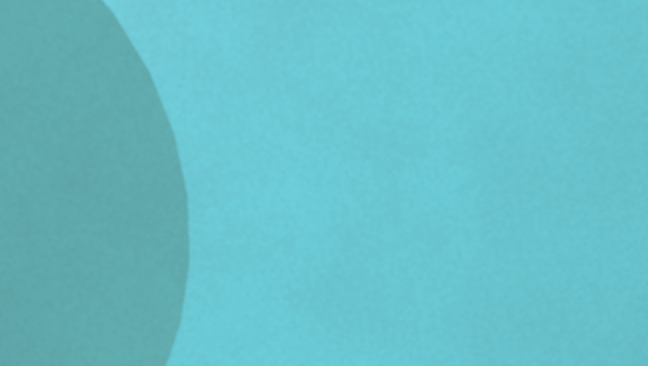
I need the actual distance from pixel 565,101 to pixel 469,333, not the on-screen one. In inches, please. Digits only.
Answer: 1.2
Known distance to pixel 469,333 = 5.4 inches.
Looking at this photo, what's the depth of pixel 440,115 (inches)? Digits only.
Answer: 5.3
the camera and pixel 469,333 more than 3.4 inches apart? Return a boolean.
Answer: true
